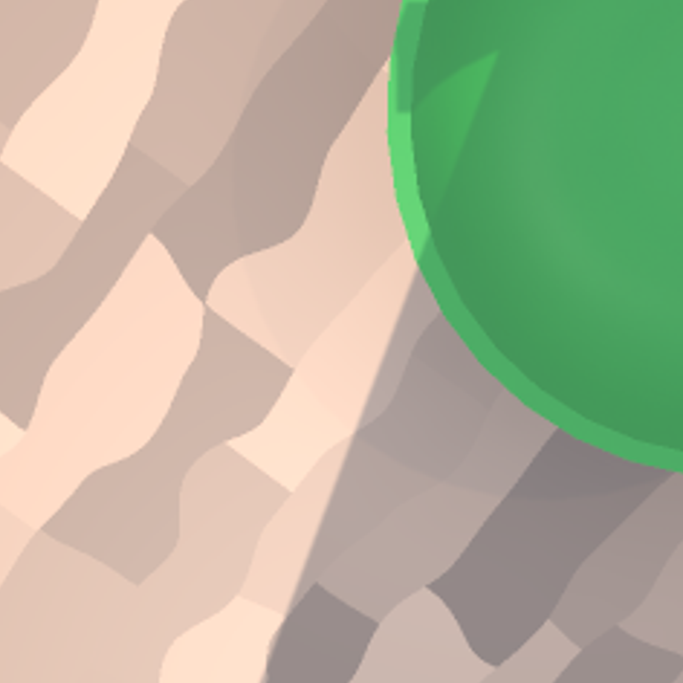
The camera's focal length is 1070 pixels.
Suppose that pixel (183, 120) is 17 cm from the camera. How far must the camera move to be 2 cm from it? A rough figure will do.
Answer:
15 cm
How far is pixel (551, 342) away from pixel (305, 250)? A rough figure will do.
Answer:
4 cm
